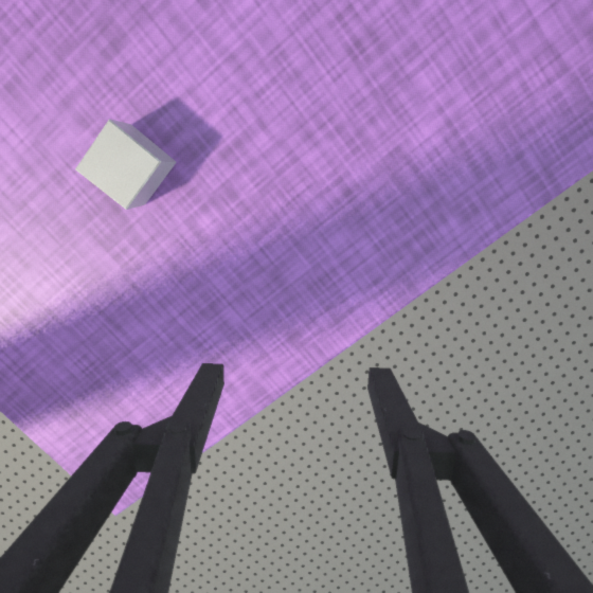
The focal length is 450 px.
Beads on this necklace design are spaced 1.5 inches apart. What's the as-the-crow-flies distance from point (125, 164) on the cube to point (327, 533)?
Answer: 51.5 inches
